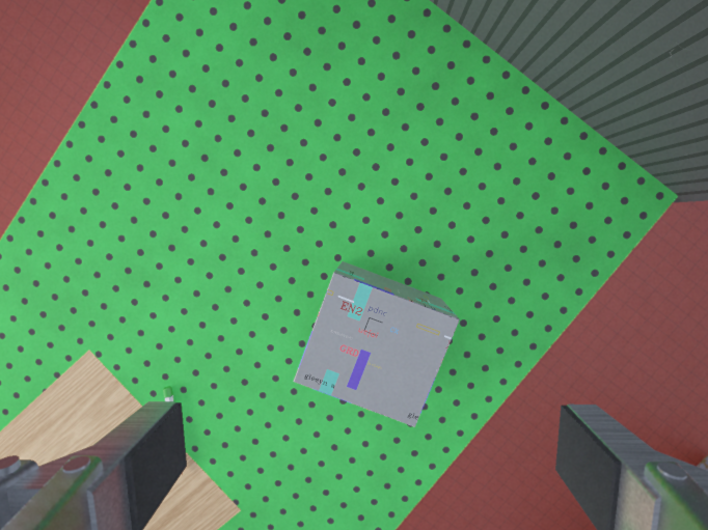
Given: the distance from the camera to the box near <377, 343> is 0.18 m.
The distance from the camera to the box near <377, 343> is 0.18 m.
